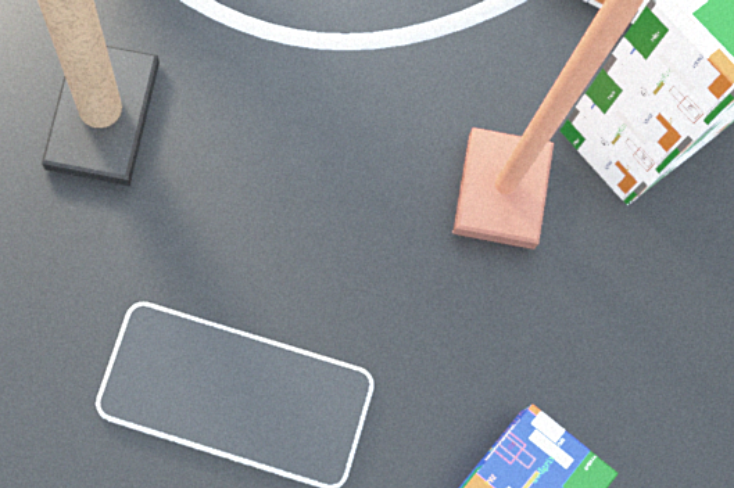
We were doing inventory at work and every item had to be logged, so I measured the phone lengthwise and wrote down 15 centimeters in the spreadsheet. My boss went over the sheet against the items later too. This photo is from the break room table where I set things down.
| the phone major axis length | 15 centimeters |
